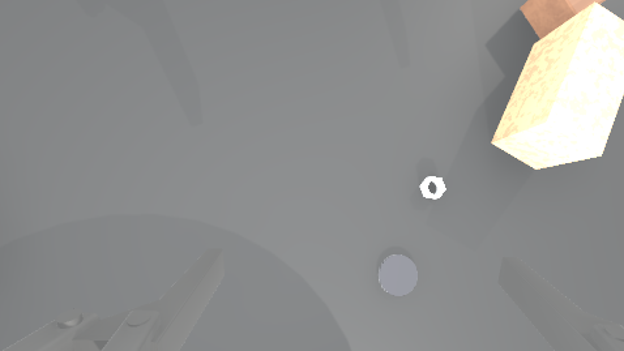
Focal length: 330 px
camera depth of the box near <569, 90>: 5.1 inches.
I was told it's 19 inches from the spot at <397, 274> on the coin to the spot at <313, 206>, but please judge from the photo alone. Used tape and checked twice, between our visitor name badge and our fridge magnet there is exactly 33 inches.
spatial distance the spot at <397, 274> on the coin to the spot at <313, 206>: 1.9 inches.
